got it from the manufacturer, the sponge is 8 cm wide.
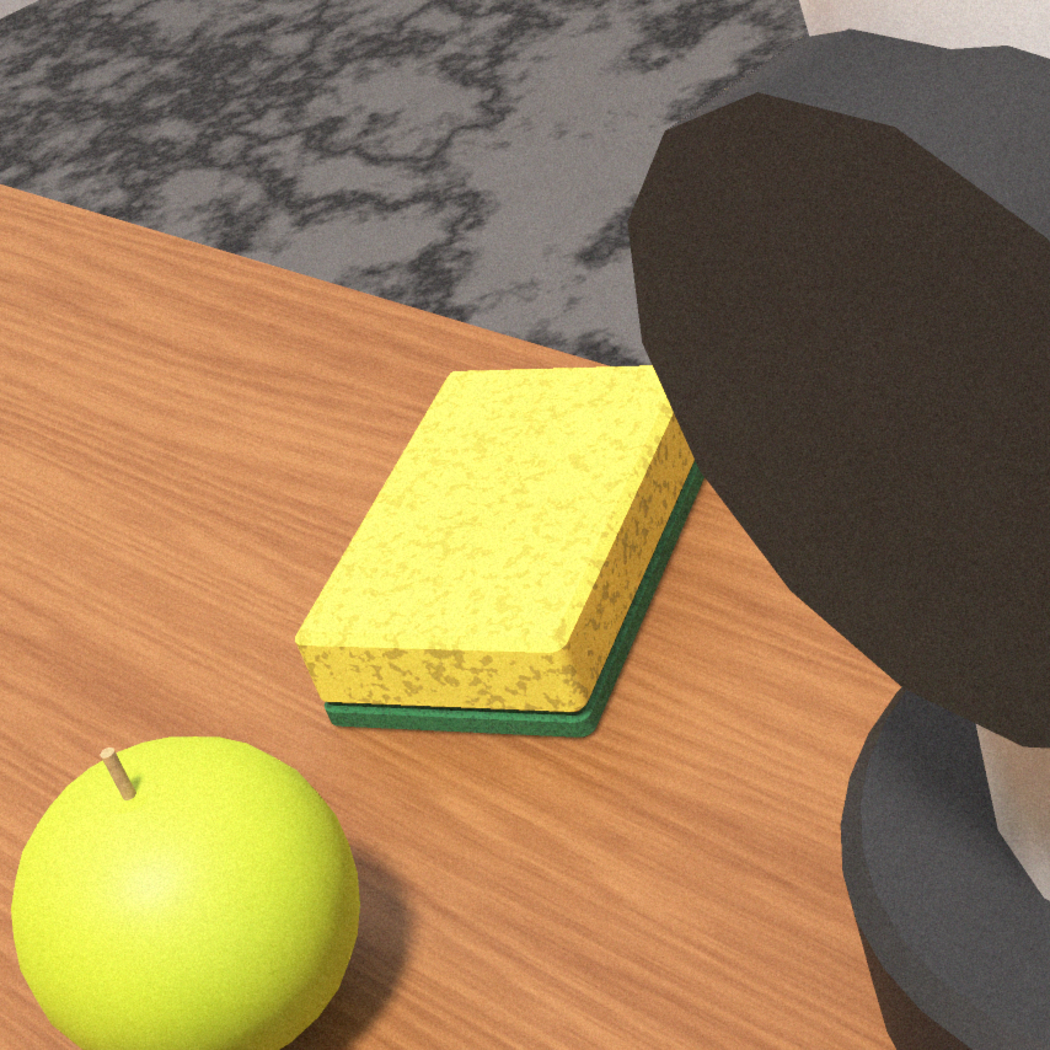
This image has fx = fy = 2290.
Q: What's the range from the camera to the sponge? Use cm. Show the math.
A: Actual size ~ 8.0 cm, as given
Opposite edges: (378, 495), (646, 611)
Size in the image = sqrt((646 - 378)**2 + (611 - 495)**2) = 292 px
Depth = focal length * actual size / size in the image = 2290 * 8.0 / 292 = 62.7 cm
